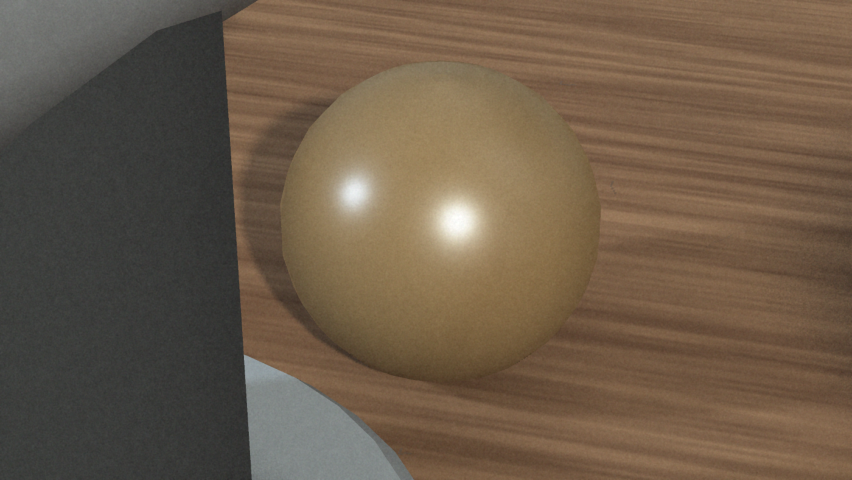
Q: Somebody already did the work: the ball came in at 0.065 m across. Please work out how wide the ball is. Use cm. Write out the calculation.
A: Actual size = 6.5 cm (given)
There's nothing to calculate: the width is 6.5 cm.
